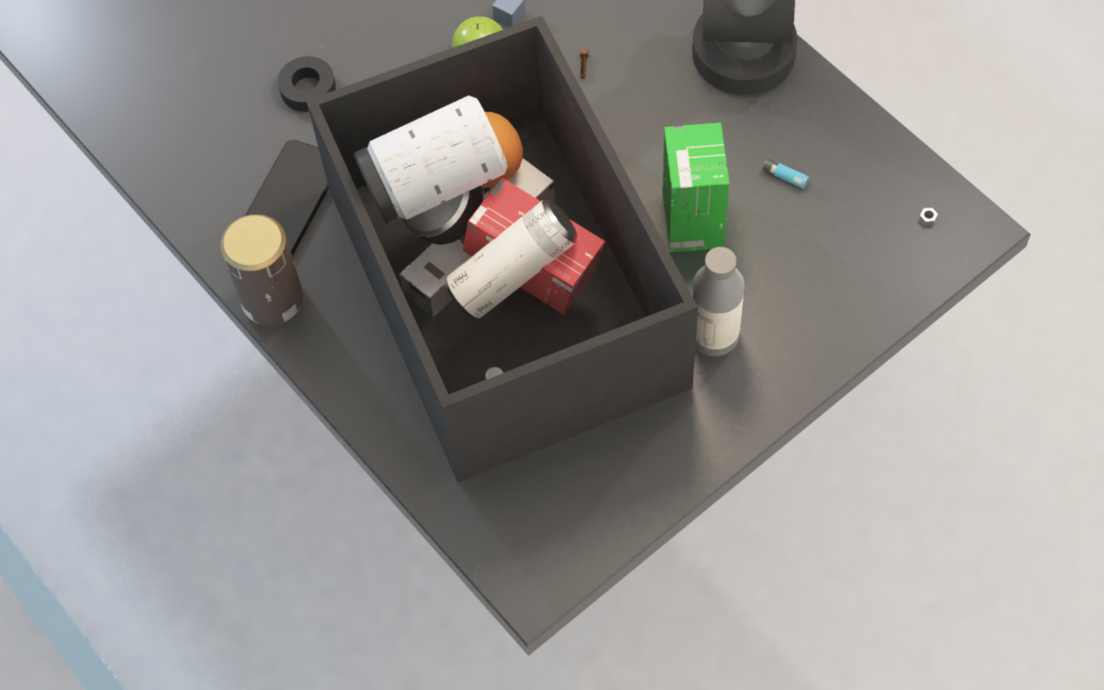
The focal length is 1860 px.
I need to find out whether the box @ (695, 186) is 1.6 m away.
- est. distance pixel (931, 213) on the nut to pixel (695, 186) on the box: 0.3 m
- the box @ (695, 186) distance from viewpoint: 1.9 m
